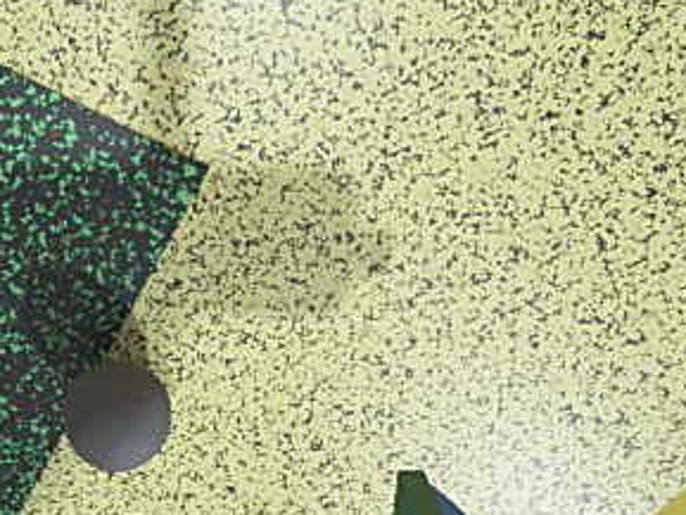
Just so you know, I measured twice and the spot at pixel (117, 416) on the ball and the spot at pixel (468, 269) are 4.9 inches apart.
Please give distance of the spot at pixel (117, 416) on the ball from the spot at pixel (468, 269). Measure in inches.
4.9 inches
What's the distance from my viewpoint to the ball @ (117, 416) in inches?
9.4 inches
